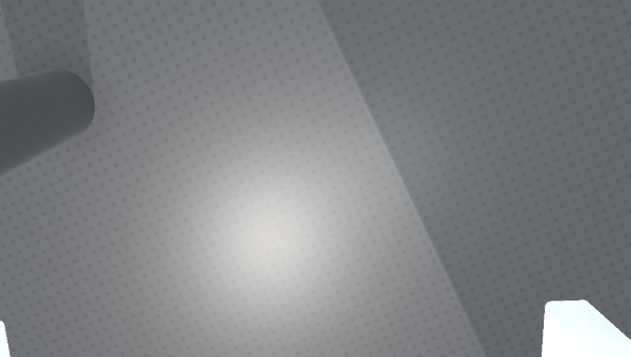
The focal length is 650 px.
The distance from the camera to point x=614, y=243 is 34 inches.
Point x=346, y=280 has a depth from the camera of 35 inches.
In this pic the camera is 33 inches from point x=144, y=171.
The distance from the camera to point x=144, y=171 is 33 inches.
